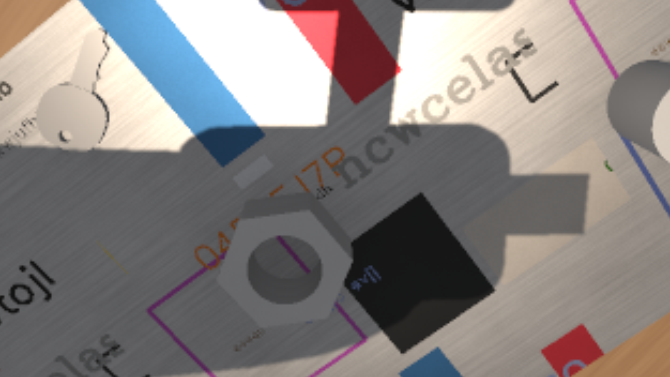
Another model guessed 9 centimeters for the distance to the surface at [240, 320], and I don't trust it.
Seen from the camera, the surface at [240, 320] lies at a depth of 25.3 centimeters.
